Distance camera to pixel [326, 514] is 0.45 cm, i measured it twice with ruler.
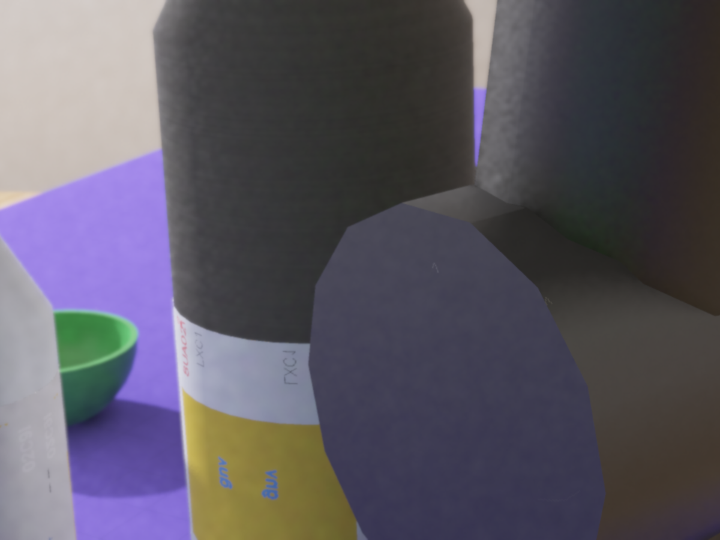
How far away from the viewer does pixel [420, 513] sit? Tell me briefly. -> 0.372 m.
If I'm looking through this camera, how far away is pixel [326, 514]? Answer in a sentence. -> That 0.45 cm doesn't fit this picture. I'd estimate 0.45 m.
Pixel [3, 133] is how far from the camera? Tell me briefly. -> Roughly 3.665 m.
